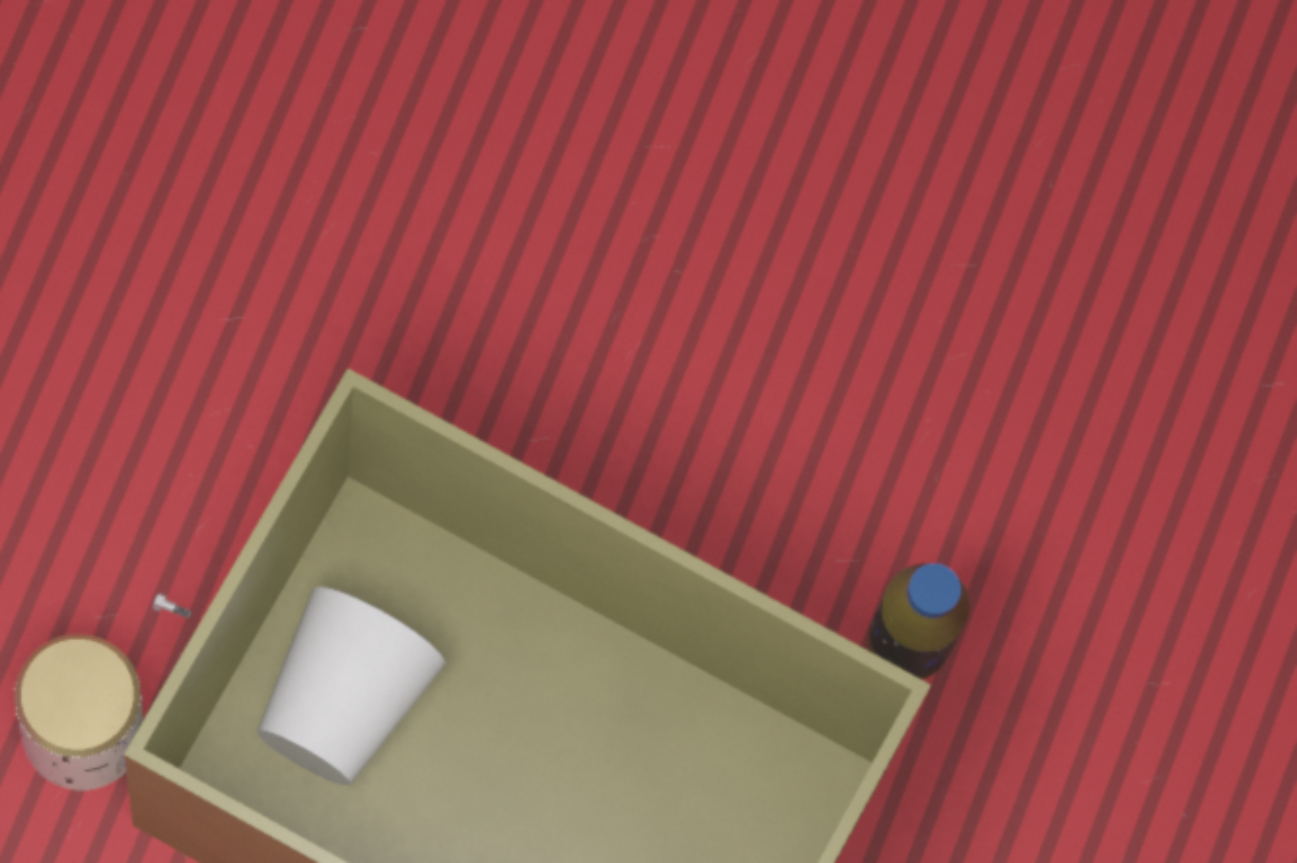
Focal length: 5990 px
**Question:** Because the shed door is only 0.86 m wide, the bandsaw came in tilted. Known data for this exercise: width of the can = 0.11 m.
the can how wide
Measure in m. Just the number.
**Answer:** 0.11

